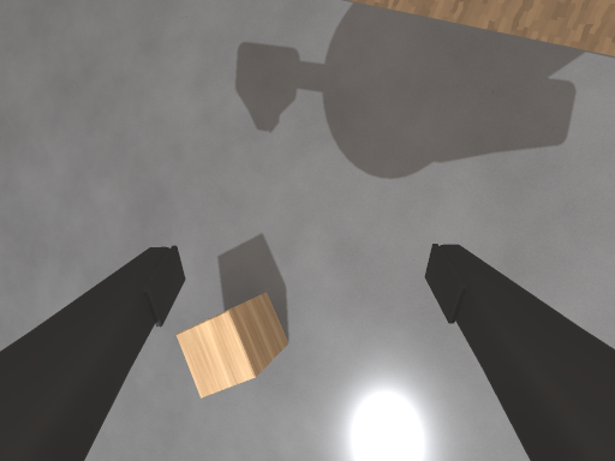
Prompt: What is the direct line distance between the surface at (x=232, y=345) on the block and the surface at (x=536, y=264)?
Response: approx. 14.6 cm

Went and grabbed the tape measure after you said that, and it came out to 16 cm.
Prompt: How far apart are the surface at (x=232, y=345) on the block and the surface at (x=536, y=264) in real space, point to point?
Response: 16 cm

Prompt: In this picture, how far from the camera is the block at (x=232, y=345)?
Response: approx. 15.6 cm

